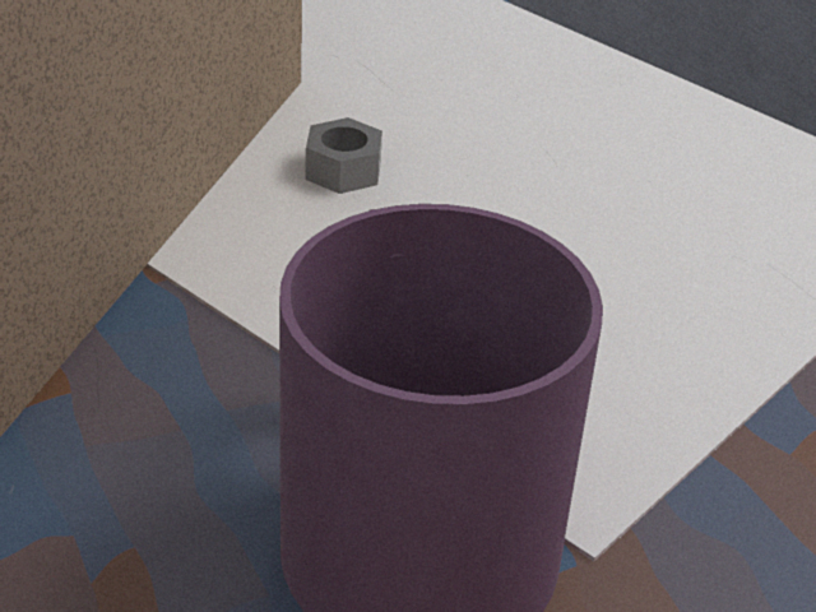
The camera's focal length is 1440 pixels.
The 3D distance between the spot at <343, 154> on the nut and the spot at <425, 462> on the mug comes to 26.5 cm.
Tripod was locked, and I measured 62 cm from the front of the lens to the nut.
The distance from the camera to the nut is 62 cm.
